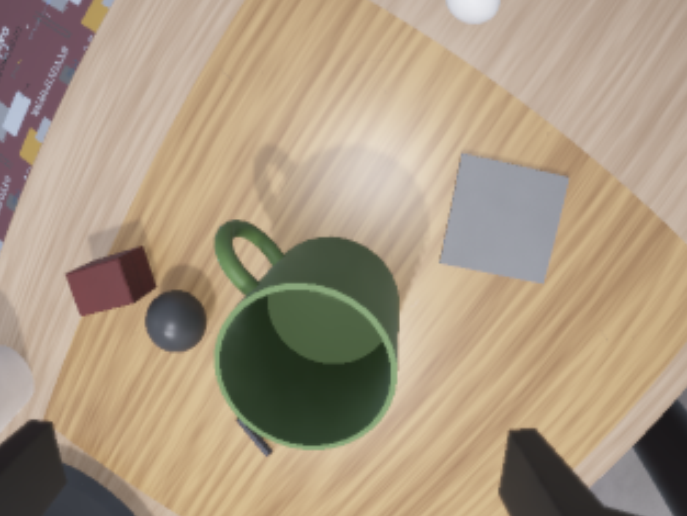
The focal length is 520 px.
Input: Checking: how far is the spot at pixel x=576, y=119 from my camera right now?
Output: about 29.9 cm
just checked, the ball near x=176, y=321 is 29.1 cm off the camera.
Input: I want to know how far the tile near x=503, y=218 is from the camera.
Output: about 28.8 cm
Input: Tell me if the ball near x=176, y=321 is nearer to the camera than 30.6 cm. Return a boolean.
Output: true
